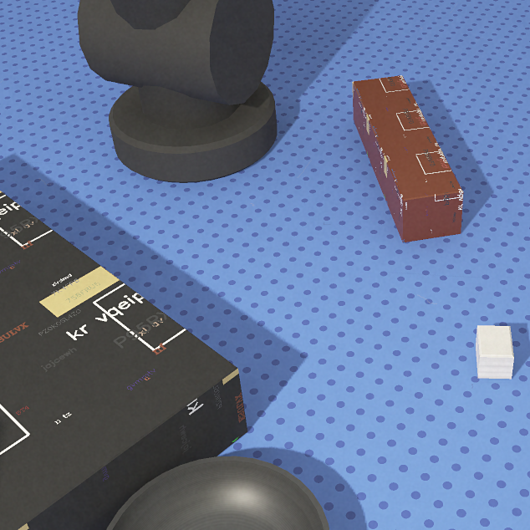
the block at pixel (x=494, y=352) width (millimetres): 22
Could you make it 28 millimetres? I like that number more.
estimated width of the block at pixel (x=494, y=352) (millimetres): 22
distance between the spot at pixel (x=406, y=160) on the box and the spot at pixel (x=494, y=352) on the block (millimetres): 188
